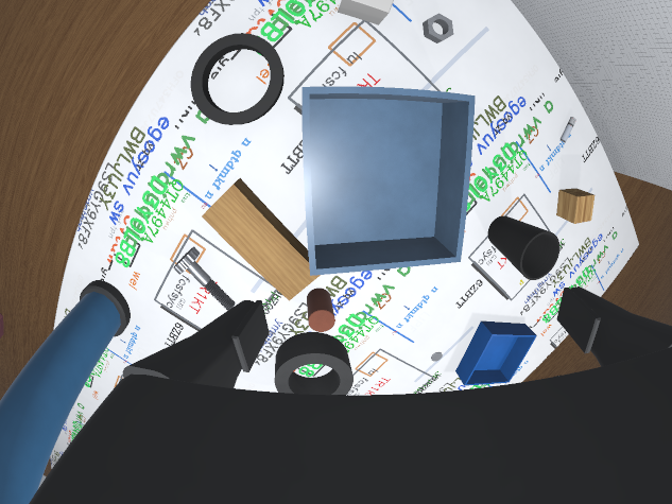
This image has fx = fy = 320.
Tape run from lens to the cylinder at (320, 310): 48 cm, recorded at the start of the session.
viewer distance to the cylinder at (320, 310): 48 cm
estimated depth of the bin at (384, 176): 48 cm
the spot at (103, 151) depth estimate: 122 cm
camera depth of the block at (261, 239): 45 cm
